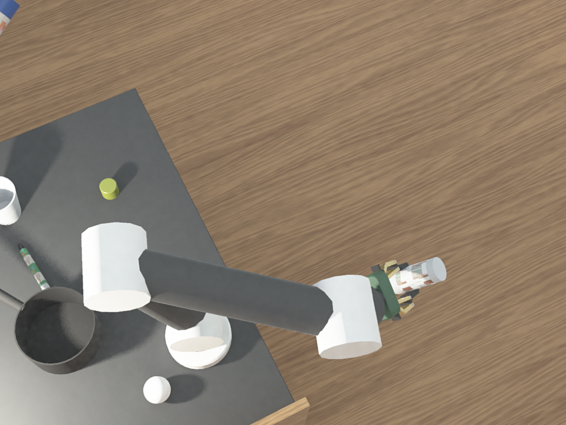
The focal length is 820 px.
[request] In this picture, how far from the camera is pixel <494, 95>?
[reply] It's 292 centimeters away.
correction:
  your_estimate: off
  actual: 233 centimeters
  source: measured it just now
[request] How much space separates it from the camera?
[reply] From what you told me, 233 centimeters.
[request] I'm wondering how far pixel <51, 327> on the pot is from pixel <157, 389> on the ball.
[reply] 23 centimeters
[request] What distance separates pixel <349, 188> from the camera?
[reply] That's 220 centimeters.
